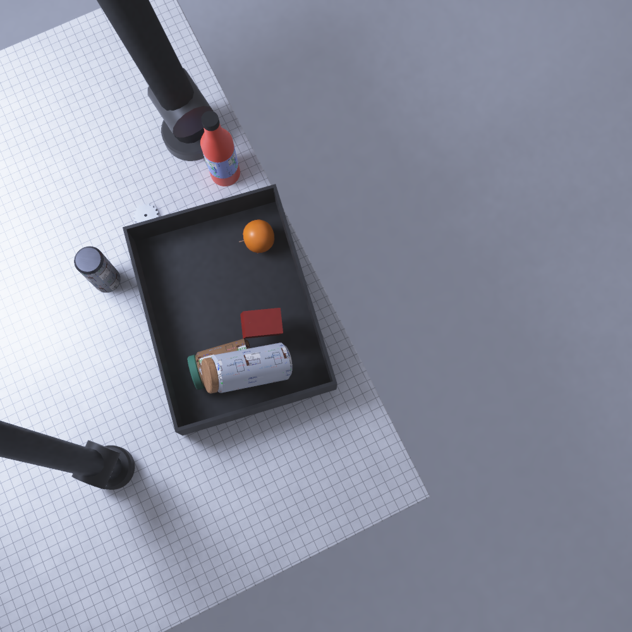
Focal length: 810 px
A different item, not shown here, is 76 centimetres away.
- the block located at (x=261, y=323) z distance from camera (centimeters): 145
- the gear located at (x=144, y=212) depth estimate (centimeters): 160
